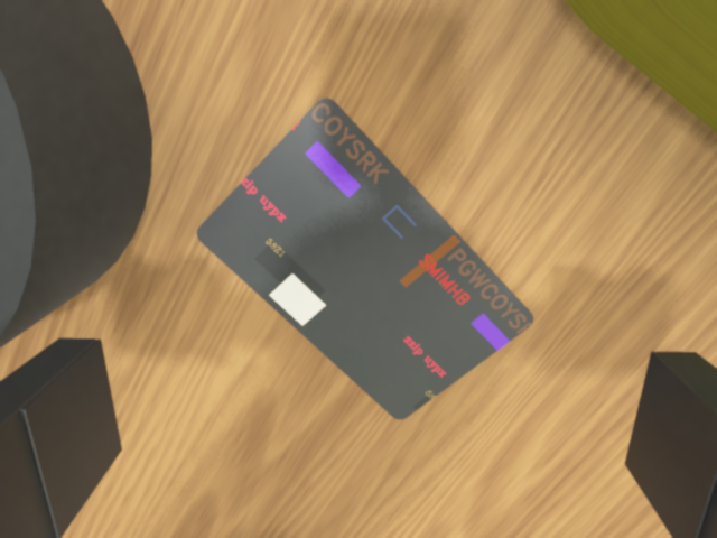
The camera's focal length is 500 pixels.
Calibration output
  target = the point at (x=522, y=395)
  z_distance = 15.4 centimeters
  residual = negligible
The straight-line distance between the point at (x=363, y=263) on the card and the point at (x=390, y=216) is 1.6 centimeters.
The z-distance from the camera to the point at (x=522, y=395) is 15.4 centimeters.
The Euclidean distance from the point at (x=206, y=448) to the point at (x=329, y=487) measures 4.4 centimeters.
